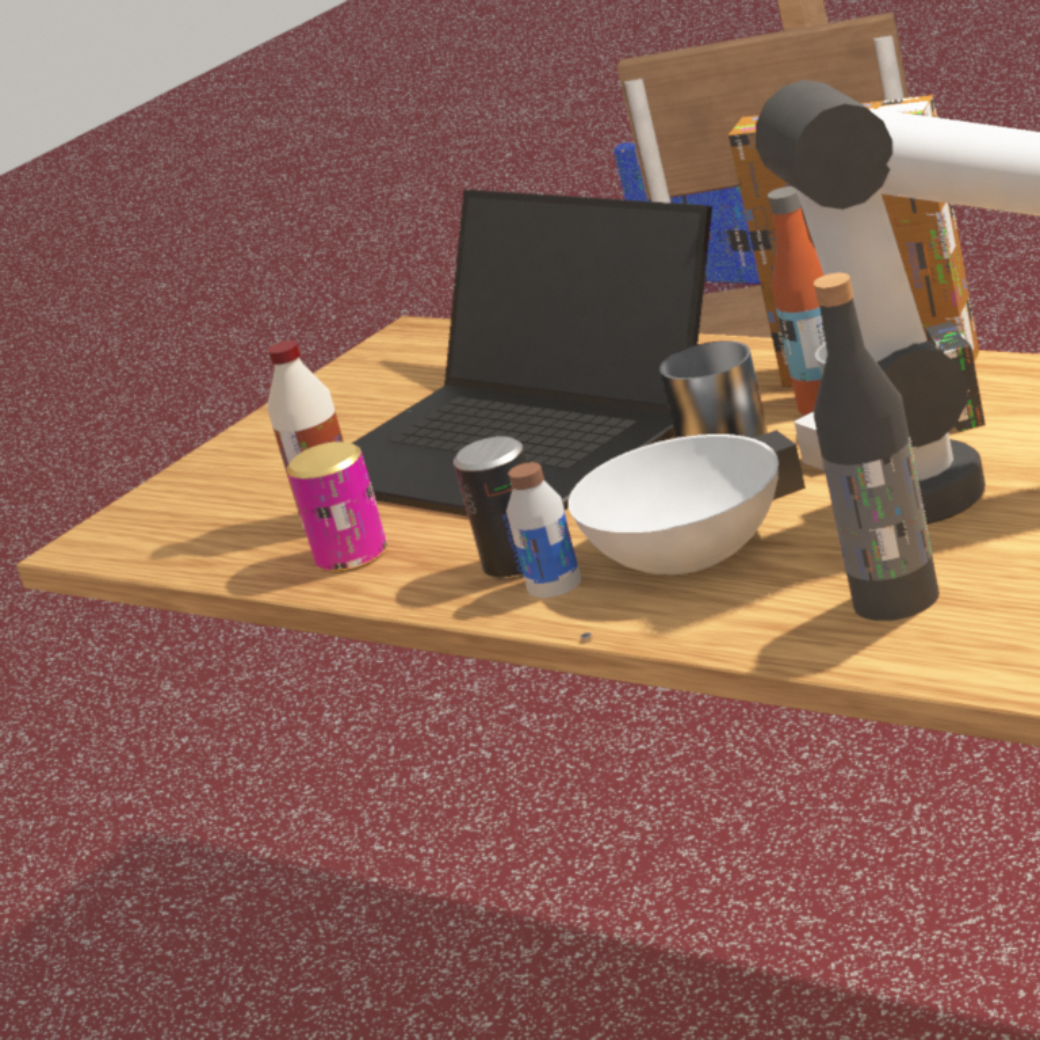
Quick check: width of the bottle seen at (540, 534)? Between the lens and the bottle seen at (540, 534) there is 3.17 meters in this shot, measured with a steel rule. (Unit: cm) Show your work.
Distance ≈ 317.0 cm (as stated)
Edges: (514, 536), (567, 523)
Size in pixels = √((567 − 514)² + (536 − 523)²) = 55 px
Focal length ≈ 2720 px
Real size = distance × size in pixels / focal length = 317.0 × 55 / 2720 = 6.4 cm
